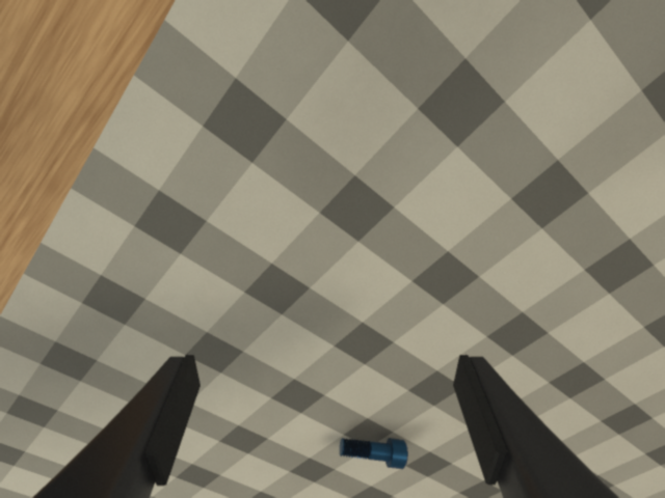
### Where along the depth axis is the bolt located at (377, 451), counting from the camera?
About 0.185 m

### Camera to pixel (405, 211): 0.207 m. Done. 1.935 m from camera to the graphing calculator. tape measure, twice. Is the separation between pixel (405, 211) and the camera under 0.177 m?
No

